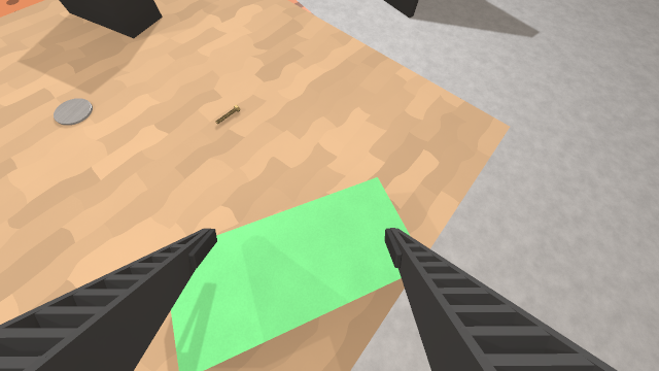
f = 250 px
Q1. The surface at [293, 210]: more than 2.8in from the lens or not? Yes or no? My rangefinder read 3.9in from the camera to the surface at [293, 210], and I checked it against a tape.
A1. Yes

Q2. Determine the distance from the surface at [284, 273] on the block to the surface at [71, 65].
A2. 7.4in

